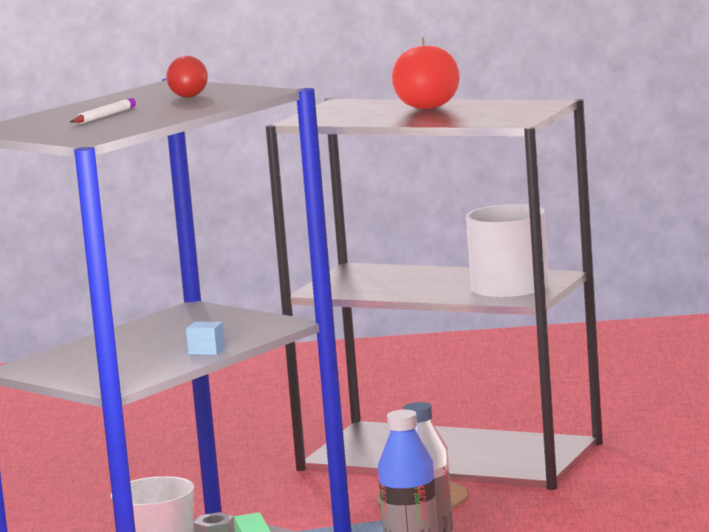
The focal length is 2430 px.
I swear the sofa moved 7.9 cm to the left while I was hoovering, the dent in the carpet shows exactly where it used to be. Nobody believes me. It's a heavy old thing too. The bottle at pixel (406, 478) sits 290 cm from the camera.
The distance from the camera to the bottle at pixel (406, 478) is 290 cm.
